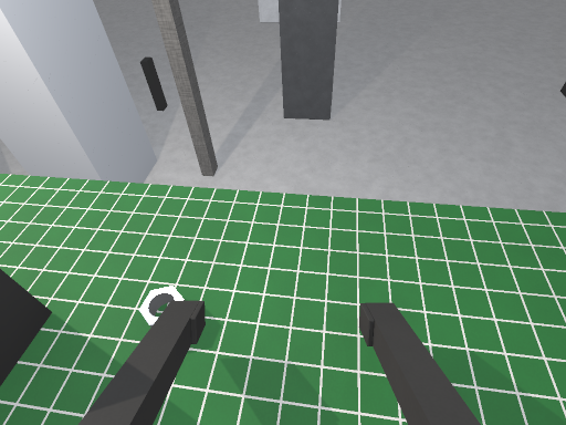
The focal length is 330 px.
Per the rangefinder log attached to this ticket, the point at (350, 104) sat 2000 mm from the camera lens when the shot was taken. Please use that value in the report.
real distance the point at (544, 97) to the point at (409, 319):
2439 mm
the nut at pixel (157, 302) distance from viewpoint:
169 mm
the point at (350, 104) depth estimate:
2000 mm
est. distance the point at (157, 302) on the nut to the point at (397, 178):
1502 mm
